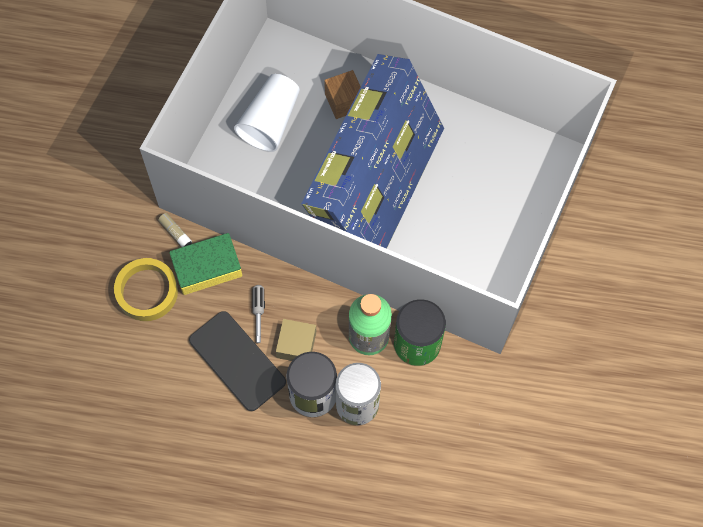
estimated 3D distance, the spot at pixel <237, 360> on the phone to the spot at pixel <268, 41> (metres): 0.57
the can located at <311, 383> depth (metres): 1.91
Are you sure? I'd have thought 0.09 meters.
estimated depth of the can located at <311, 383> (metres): 1.91
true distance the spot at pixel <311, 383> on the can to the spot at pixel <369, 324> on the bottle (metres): 0.12
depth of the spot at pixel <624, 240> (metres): 2.12
